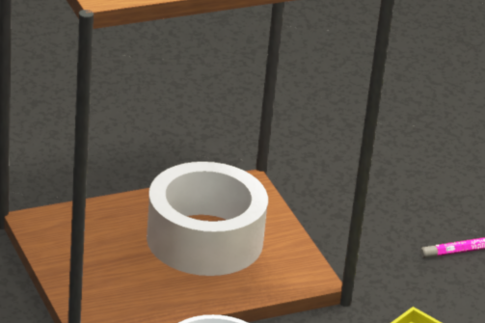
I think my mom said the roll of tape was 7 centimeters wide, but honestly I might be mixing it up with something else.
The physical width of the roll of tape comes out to 10 centimeters.
